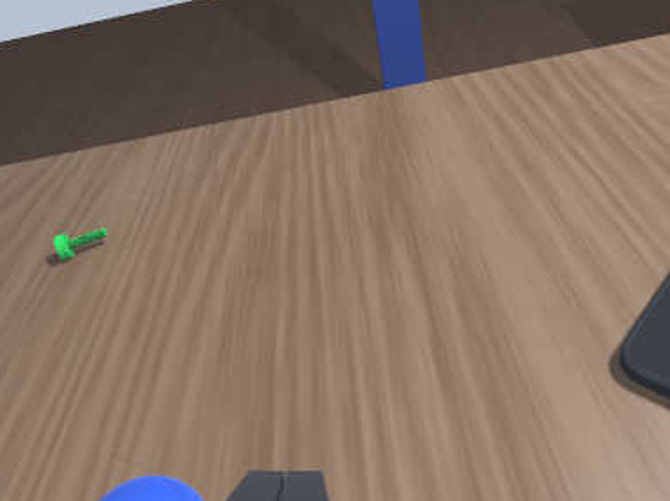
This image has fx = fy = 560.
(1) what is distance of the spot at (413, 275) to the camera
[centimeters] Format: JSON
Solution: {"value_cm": 25.9}
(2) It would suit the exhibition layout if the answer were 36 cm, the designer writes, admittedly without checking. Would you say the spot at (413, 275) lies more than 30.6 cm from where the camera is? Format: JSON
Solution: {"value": false}
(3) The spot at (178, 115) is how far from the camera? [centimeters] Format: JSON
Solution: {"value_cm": 243.7}
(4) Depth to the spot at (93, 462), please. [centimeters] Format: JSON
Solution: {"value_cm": 21.4}
